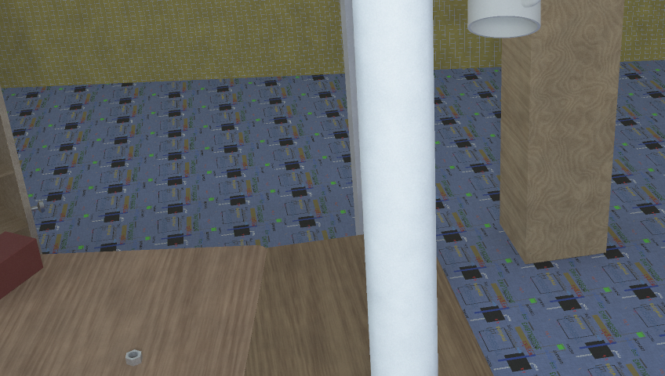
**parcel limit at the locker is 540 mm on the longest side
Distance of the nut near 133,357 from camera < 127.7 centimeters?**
yes

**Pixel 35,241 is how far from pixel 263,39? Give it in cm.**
268.1 centimeters

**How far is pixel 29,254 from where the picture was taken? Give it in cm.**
118.6 centimeters

